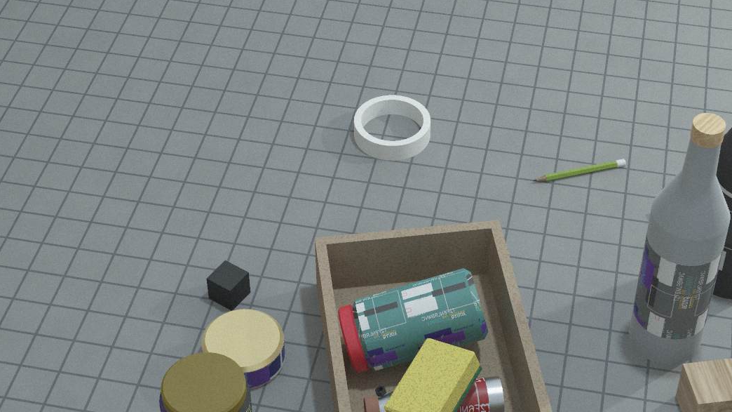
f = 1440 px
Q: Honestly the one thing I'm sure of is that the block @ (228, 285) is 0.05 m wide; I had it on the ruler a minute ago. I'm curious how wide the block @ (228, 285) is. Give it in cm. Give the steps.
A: Actual size ≈ 5.0 cm (as stated)
There's nothing to calculate: the width is 5.0 cm.
